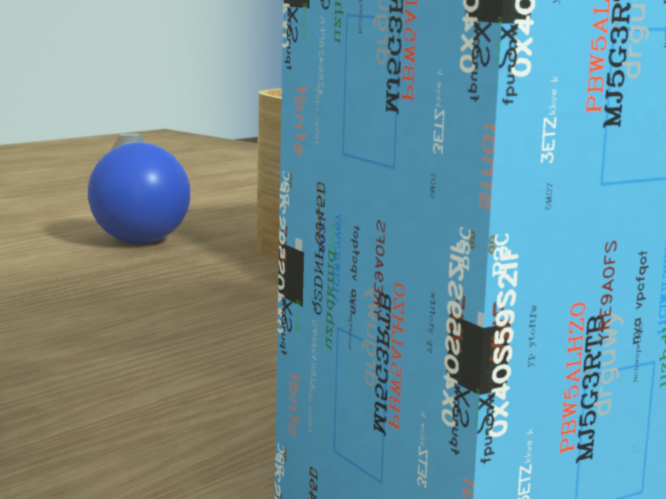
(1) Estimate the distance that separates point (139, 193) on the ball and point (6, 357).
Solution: Approximately 0.137 m
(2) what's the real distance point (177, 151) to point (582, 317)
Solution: Approximately 0.601 m
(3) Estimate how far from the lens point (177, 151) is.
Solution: Approximately 0.756 m
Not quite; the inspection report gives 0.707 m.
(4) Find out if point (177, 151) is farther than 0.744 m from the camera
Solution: No
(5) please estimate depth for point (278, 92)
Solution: Approximately 0.461 m
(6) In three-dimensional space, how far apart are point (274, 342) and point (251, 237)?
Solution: Approximately 0.142 m
